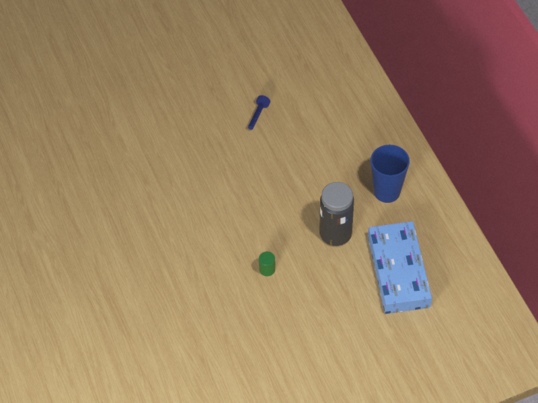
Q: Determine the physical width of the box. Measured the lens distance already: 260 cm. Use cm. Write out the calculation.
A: Depth ≈ 260.0 cm, as given
Endpoints: (376, 272), (422, 262)
Size in pixels = √((422 - 376)² + (272 - 262)²) = 47 px
Focal length ≈ 1350 px
True size = depth × size in pixels / focal length = 260.0 × 47 / 1350 = 9.1 cm
